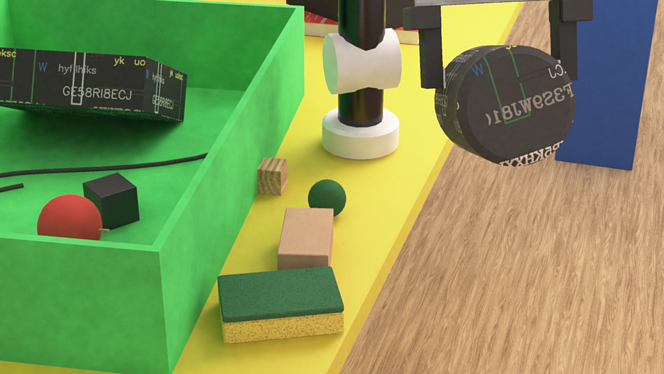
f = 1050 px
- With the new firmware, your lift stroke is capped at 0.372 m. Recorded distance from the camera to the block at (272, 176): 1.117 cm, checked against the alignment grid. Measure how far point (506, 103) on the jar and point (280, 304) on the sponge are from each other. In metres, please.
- 0.269 m
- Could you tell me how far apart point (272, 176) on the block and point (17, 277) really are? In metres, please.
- 0.354 m
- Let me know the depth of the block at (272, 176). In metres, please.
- It looks closer to 1.117 m, so I'd double-check that 1.117 cm.
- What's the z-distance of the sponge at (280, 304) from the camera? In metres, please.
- 0.893 m
